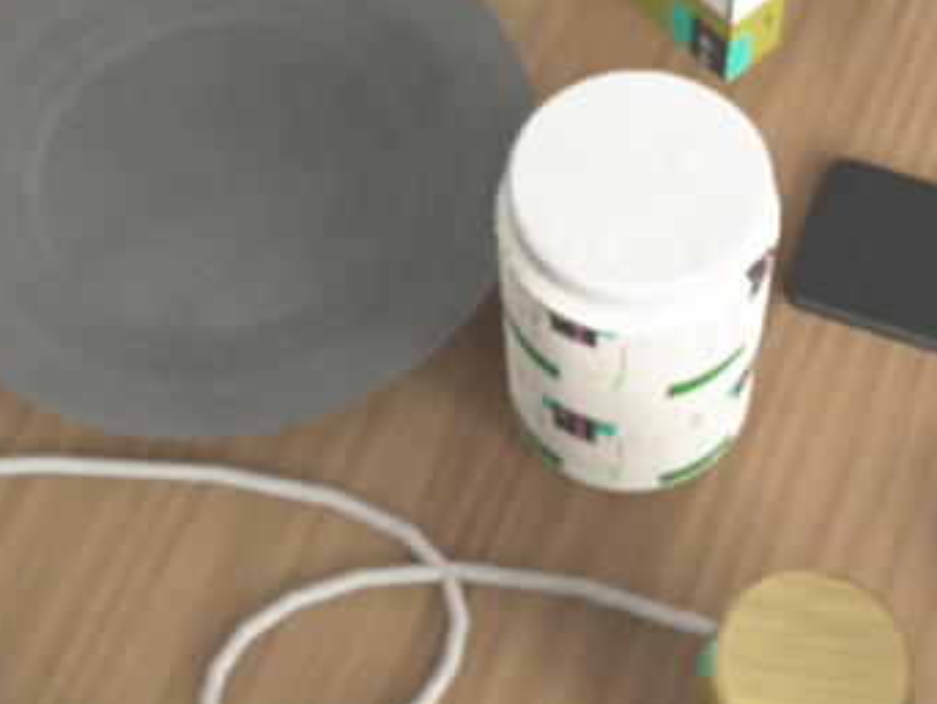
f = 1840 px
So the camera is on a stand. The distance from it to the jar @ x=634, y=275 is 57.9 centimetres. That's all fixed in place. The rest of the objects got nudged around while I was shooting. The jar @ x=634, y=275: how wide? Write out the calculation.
Distance from the camera: about 57.9 cm (your figure)
Endpoints: (502, 280), (765, 280)
Apparent size = 765 - 502 = 263 px
Physical size = distance from the camera * apparent size / focal length = 57.9 * 263 / 1840 = 8.3 cm
